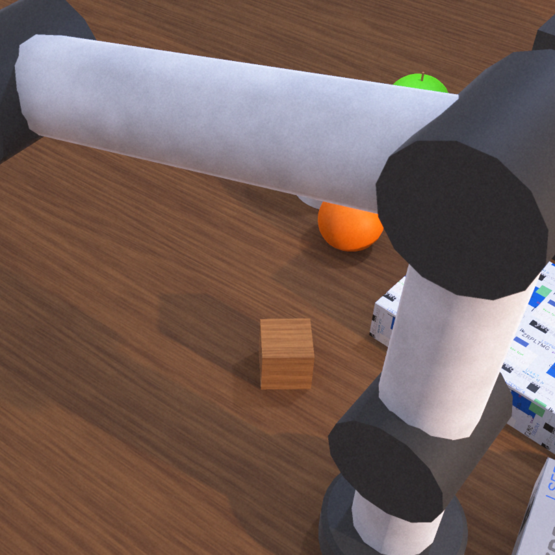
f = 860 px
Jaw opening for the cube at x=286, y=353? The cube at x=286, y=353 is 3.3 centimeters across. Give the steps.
Real span ≈ 3.3 cm (your figure)
No estimate is needed, so the answer is 3.3 cm.
